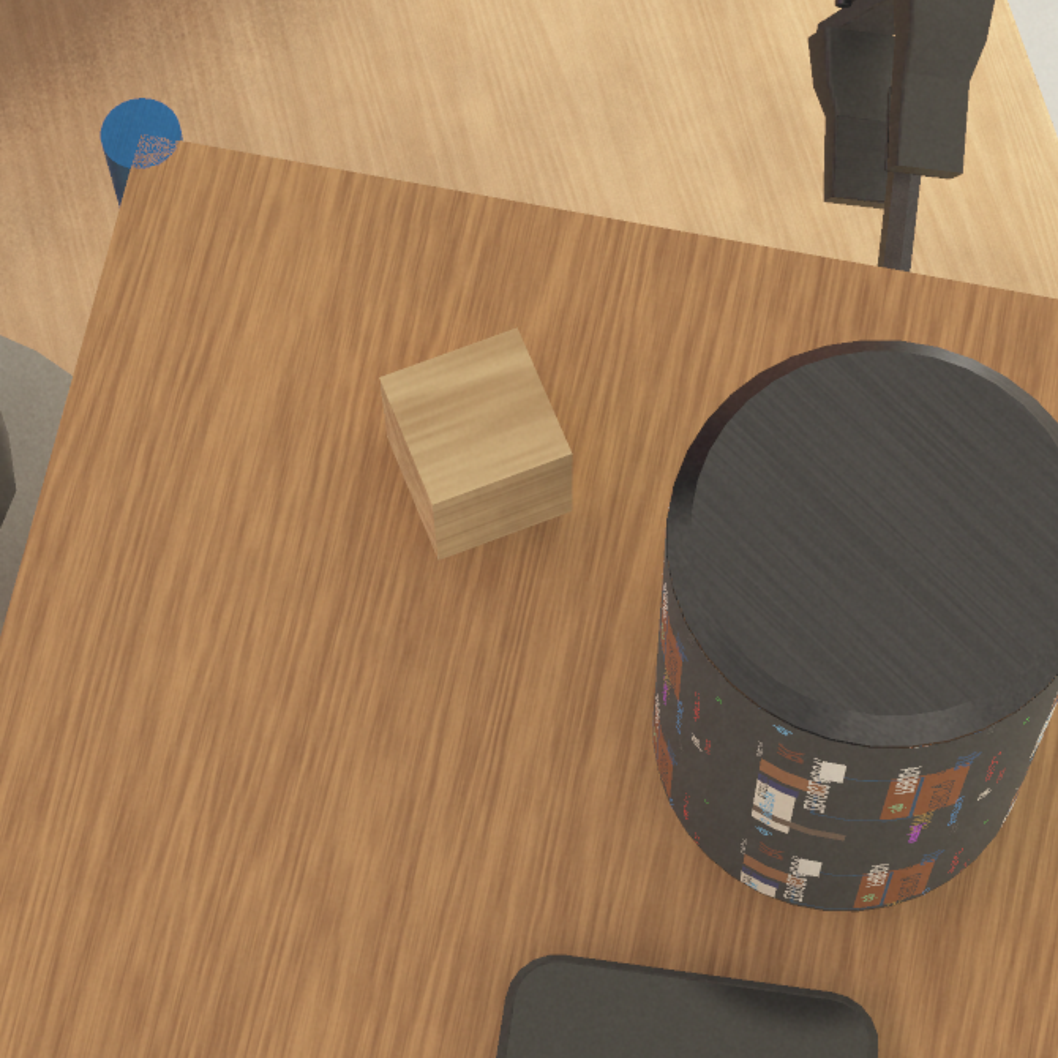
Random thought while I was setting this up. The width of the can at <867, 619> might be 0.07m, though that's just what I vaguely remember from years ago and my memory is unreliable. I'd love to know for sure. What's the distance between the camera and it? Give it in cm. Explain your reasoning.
True size ≈ 7.3 cm
Edge pixels: (666, 545), (1057, 702)
Size in the image = √((1057 - 666)² + (702 - 545)²) = 421 px
Focal length ≈ 3240 px
Depth = focal length × true size / size in the image = 3240 × 7.3 / 421 = 56.2 cm
